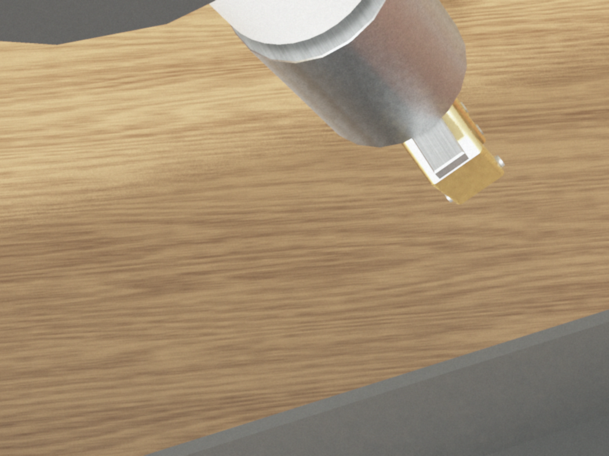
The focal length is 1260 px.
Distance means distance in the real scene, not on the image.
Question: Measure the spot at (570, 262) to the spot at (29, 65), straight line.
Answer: 29.8 centimeters

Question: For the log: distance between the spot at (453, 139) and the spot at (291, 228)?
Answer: 25.2 centimeters

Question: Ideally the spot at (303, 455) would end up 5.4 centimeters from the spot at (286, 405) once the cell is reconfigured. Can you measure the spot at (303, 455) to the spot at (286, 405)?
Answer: 12.9 centimeters

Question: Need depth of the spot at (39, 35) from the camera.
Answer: 25.8 centimeters

